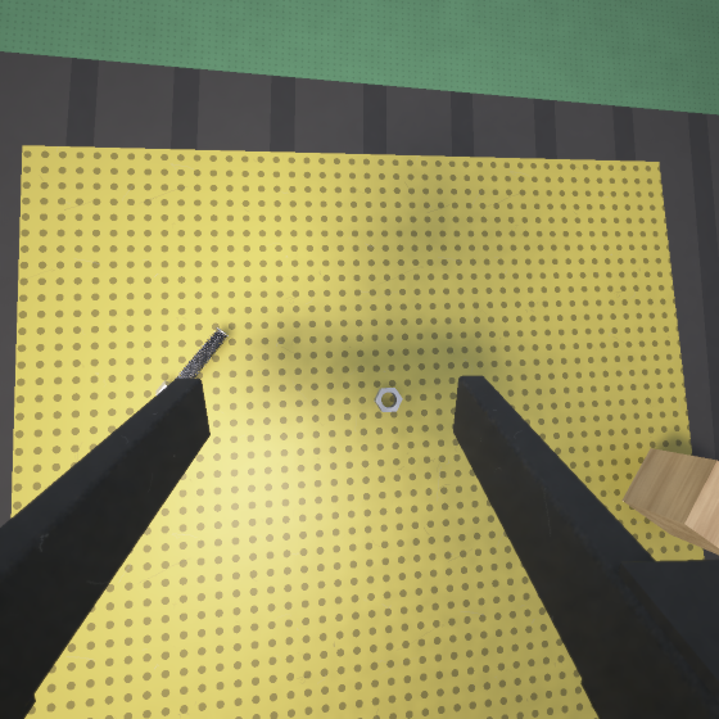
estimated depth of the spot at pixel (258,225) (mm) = 198
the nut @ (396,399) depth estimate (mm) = 193
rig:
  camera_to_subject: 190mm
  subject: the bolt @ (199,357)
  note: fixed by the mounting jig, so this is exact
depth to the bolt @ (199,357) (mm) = 190
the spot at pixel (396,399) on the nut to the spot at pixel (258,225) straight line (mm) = 130
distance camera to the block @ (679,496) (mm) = 190
